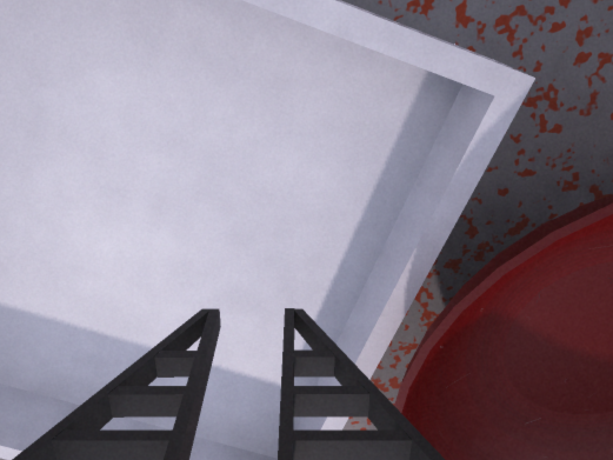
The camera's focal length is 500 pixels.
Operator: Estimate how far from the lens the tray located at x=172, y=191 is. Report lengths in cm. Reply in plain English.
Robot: That's 18.5 cm.
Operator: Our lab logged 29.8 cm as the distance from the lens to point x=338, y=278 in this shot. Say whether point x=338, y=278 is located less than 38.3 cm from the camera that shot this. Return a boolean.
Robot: True
